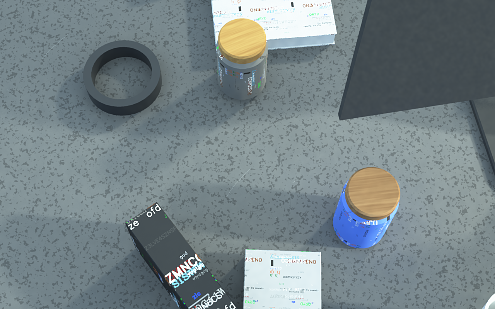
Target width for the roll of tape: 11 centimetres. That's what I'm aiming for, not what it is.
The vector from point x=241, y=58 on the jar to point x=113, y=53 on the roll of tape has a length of 20 centimetres.
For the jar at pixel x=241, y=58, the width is 6 centimetres.
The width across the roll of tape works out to 10 centimetres.
